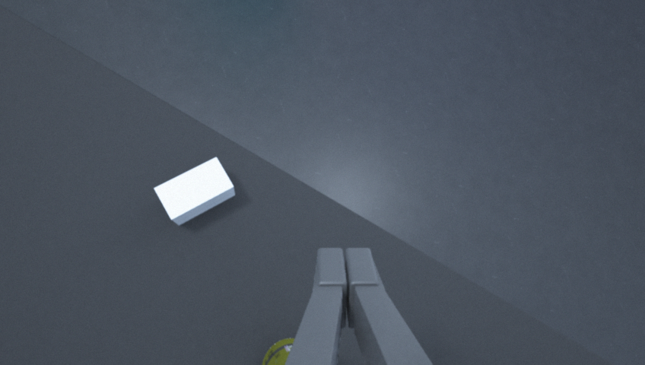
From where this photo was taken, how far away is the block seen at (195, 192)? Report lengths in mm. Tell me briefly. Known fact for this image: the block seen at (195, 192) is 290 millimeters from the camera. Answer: From what you told me, 290 millimetres.
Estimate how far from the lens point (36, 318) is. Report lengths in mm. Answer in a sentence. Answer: It's 275 millimetres away.
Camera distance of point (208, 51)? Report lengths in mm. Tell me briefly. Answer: 1207 millimetres from the camera.
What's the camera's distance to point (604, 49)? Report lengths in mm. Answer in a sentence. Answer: It's 1522 millimetres away.
